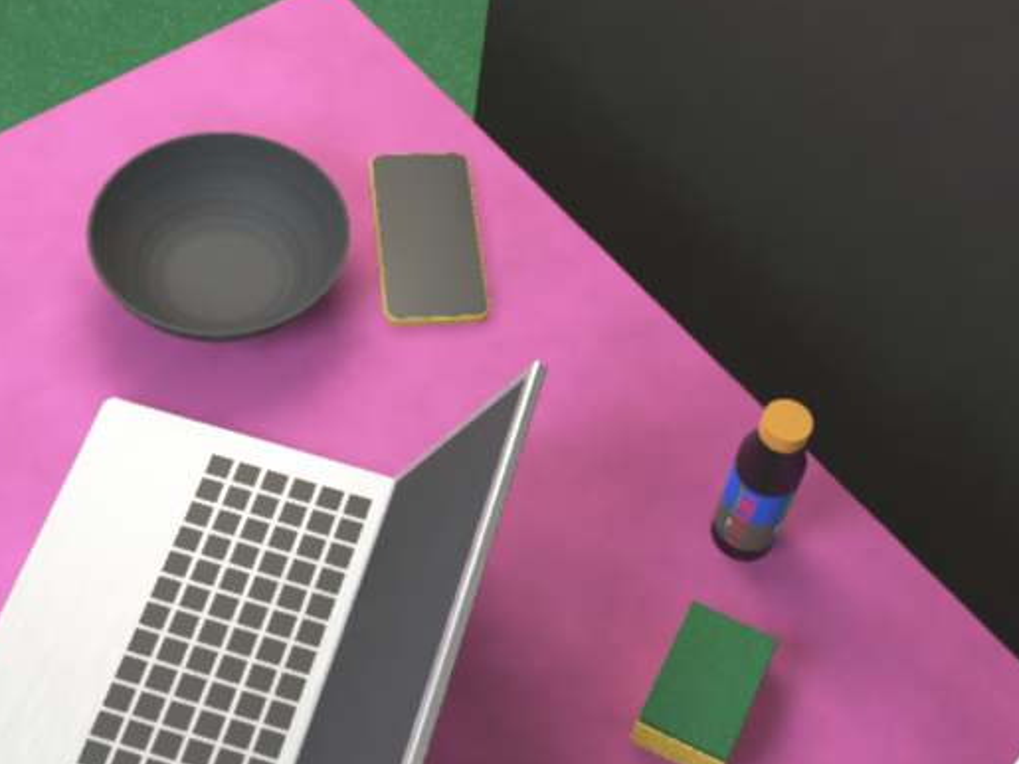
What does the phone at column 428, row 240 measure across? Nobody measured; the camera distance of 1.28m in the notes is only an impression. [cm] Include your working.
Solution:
Distance ≈ 134.4 cm
Endpoints: (376, 243), (476, 233)
Apparent size = sqrt((476 - 376)^2 + (243 - 233)^2) = 100 px
Focal length ≈ 1840 px
Actual size = distance * apparent size / focal length = 134.4 * 100 / 1840 = 7.3 cm
